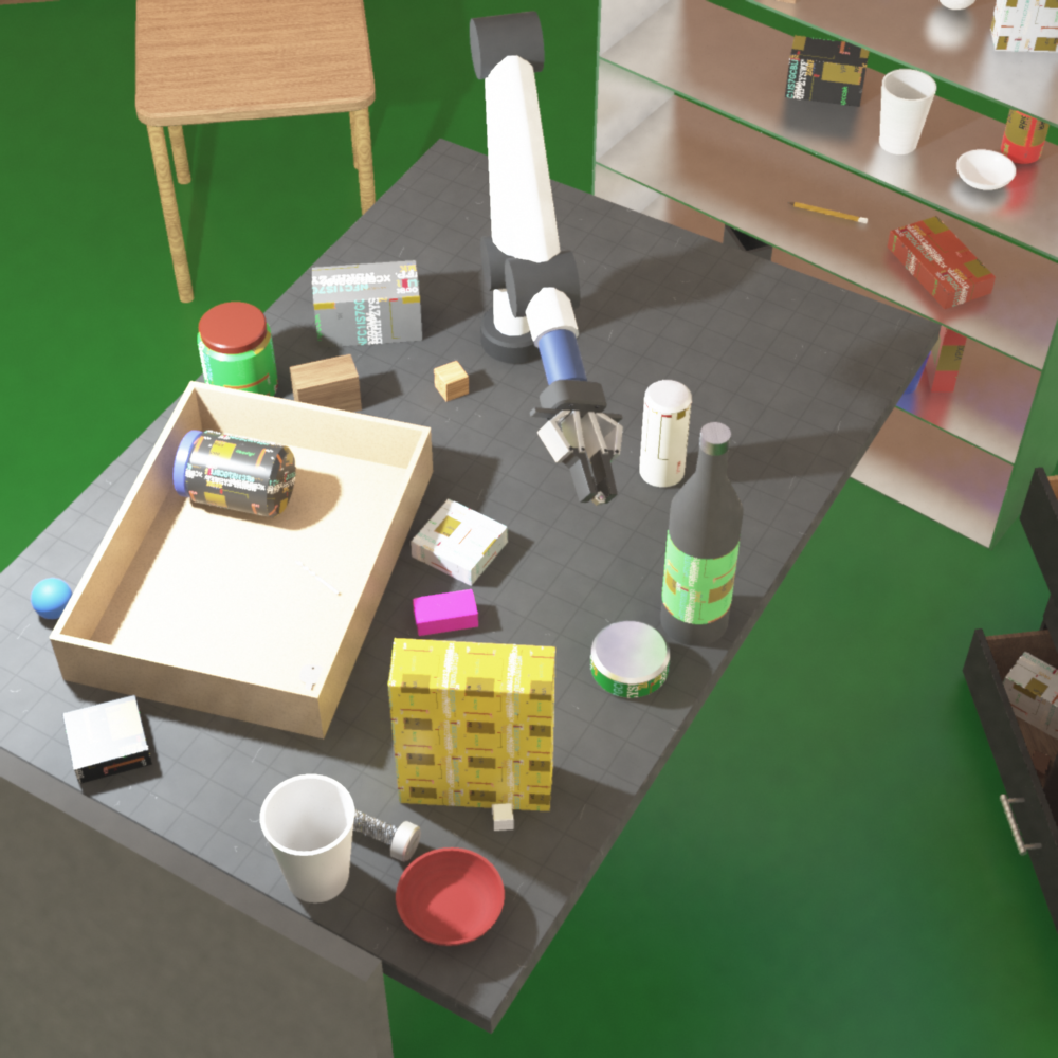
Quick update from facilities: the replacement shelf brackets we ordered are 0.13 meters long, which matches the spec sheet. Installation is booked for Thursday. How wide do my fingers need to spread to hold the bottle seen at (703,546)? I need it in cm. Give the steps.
Depth: about 189.8 cm
Edges: (669, 529), (739, 538)
Size in pixels = sqrt((739 - 669)^2 + (538 - 529)^2) = 71 px
Focal length: about 1820 px
Physical size = depth * size in pixels / focal length = 189.8 * 71 / 1820 = 7.4 cm
